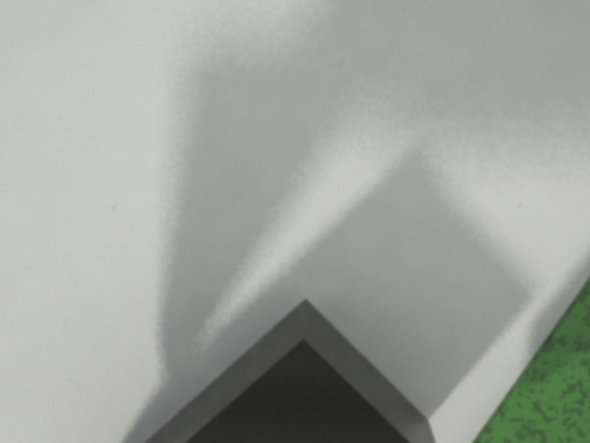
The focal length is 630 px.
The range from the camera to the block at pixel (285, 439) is 5.1 inches.
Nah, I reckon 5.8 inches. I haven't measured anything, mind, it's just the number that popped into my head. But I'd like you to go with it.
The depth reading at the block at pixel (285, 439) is 5.1 inches.
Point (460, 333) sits 5.9 inches from the camera.
